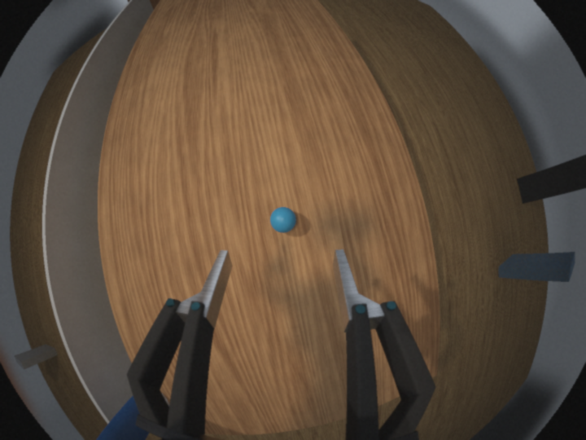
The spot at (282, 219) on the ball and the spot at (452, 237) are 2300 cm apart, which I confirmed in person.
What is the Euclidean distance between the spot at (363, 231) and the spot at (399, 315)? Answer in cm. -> 27.6 cm.
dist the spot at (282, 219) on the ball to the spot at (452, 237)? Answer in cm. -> It looks closer to 158.1 cm, so I'd double-check that 2300 cm.
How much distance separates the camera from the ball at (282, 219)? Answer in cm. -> 29.1 cm.
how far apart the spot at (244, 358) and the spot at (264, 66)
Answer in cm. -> 60.5 cm.
